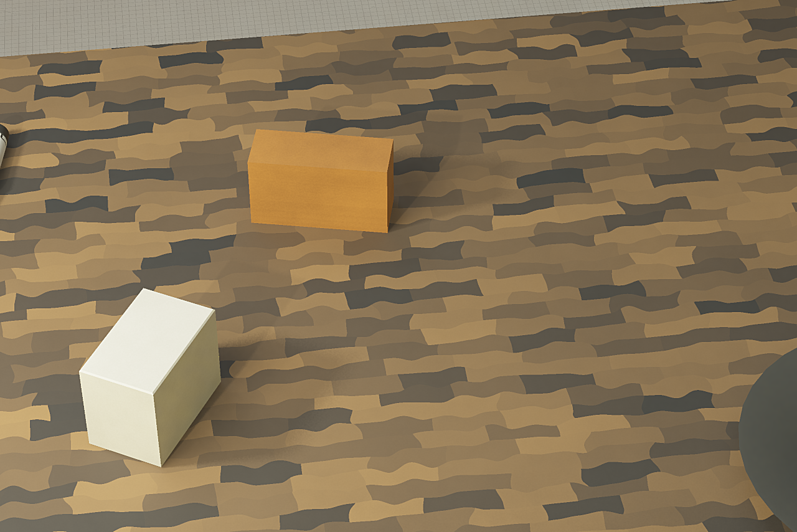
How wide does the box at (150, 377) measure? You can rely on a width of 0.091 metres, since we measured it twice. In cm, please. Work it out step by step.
Physical span ≈ 9.1 cm (given)
Answer: 9.1 cm
